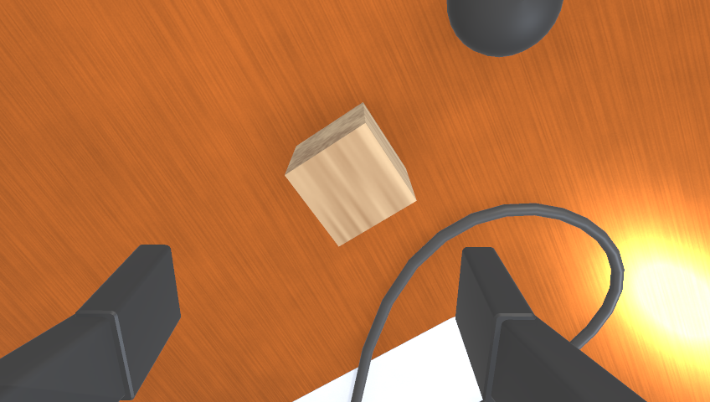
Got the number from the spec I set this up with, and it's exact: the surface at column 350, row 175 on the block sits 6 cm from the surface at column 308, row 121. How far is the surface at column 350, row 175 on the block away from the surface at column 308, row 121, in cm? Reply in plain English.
No need to estimate: it's 6 cm.

